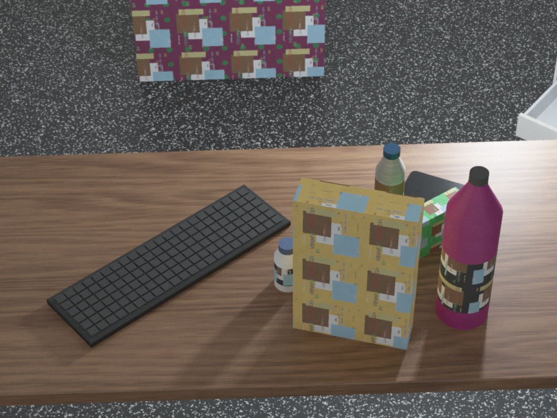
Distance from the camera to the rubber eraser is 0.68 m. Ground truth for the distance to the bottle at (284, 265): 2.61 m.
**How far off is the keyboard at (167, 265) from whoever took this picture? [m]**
2.69 m from the camera.

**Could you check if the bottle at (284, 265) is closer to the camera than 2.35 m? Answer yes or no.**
no

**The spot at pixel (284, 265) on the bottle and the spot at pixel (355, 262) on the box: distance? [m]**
I get 0.23 m.

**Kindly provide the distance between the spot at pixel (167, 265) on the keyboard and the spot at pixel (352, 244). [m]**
Straight line: 0.46 m.

